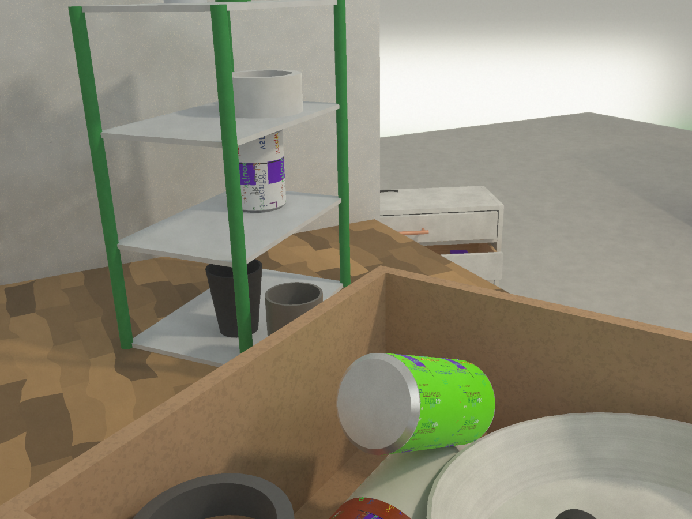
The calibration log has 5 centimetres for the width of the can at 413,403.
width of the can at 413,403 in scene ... 5 centimetres.
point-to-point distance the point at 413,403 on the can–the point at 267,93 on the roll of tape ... 41 centimetres.
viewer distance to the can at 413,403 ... 35 centimetres.
